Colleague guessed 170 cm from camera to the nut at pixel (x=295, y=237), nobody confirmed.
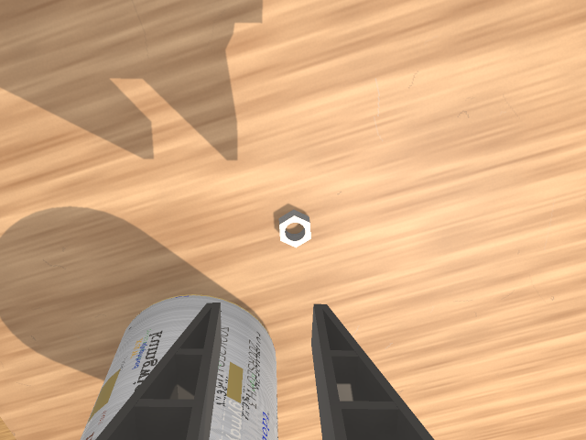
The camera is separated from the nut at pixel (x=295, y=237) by 22 cm.
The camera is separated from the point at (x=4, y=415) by 26 cm.
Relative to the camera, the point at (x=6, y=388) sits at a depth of 25 cm.
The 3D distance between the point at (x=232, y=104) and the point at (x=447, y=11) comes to 8 cm.
